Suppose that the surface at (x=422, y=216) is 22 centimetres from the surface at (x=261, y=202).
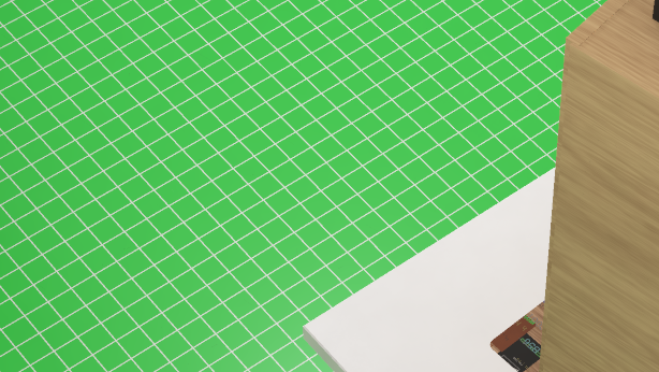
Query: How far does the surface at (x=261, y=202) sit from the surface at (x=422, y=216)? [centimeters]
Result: 22
